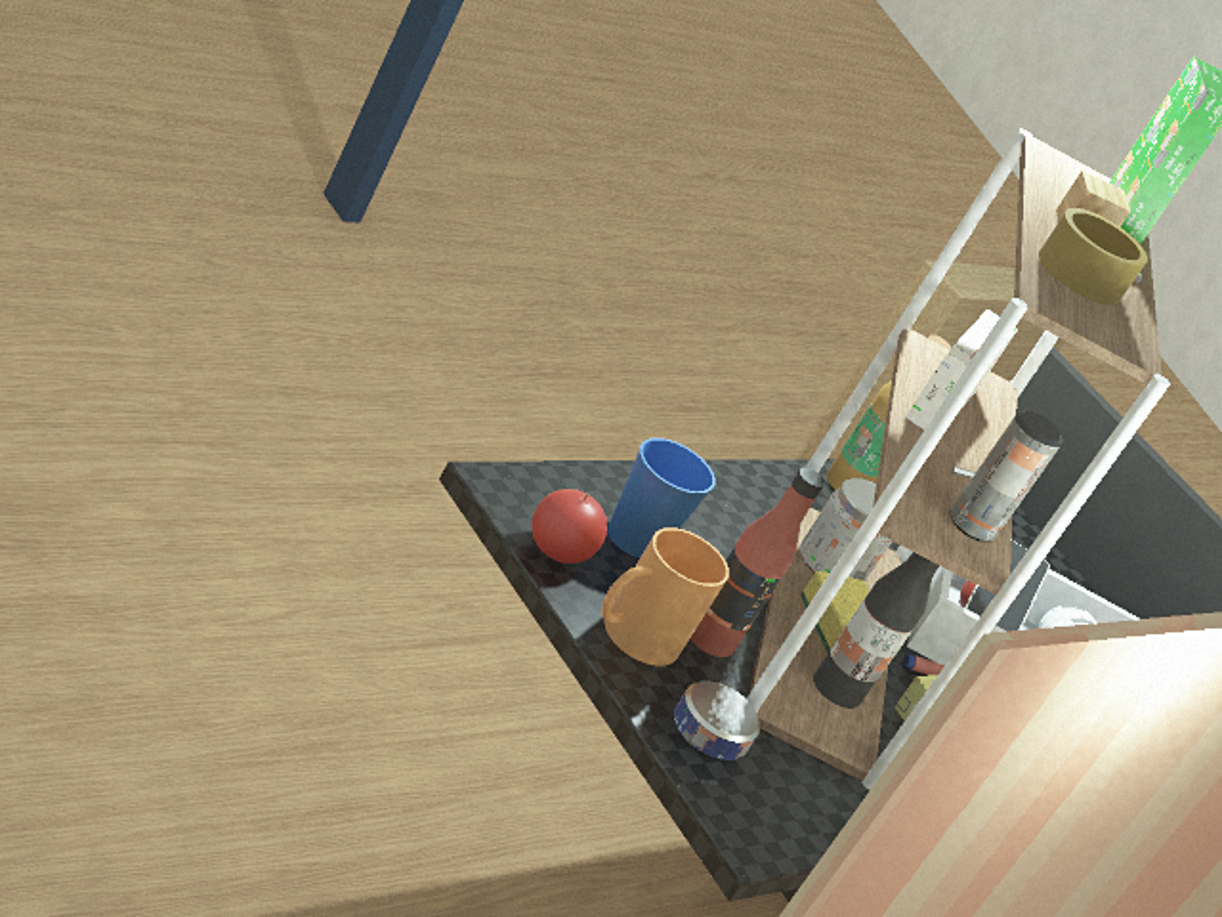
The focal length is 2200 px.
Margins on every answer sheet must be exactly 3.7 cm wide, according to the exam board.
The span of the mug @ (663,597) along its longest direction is 14 cm.
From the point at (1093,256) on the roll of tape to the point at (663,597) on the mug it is 55 cm.
